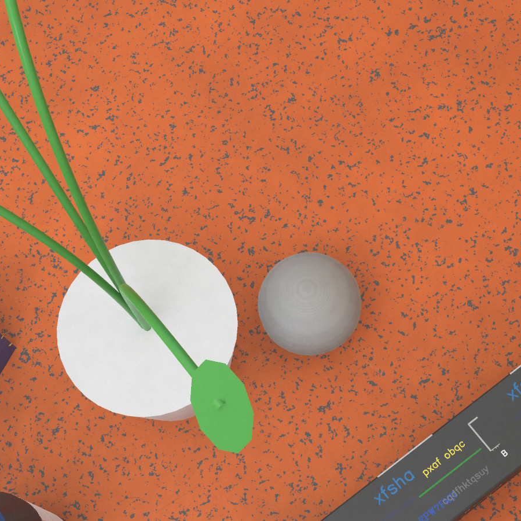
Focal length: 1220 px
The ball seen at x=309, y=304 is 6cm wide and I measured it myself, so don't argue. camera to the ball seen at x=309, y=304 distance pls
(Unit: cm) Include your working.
Real size: about 6.0 cm, as given
Opposite edges: (259, 311), (360, 296)
Size in pixels = sqrt((360 - 259)^2 + (311 - 296)^2) = 102 px
Distance = focal length * real size / size in pixels = 1220 * 6.0 / 102 = 71.8 cm
